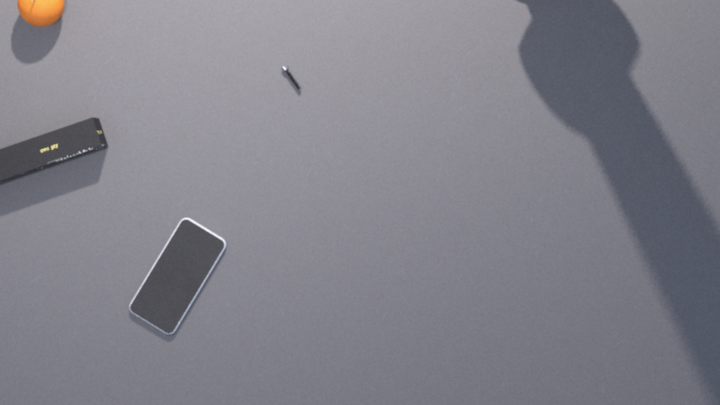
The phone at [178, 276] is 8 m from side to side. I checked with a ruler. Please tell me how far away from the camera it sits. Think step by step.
8 m can't be right, so I'll go by the picture.
True size ≈ 7.7 cm
Endpoints: (154, 262), (199, 289)
Size in pixels = √((199 - 154)² + (289 - 262)²) = 52 px
Focal length ≈ 980 px
Distance = focal length × true size / size in pixels = 980 × 7.7 / 52 = 145.1 cm
